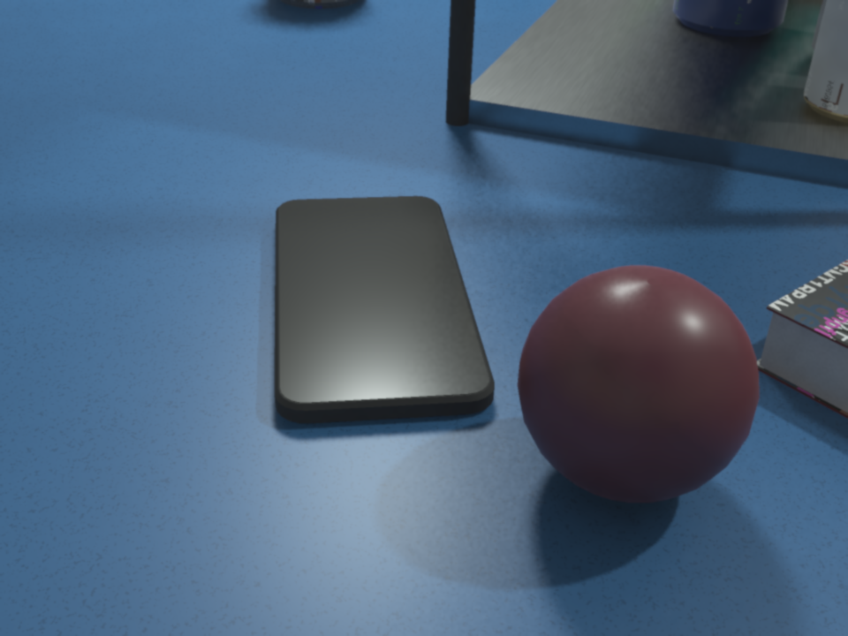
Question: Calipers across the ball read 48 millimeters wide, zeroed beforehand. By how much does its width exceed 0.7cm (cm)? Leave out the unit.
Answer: 4.1

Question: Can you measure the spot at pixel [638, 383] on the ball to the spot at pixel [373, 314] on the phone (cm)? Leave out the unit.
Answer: 9.8

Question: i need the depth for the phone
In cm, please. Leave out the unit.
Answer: 26.6

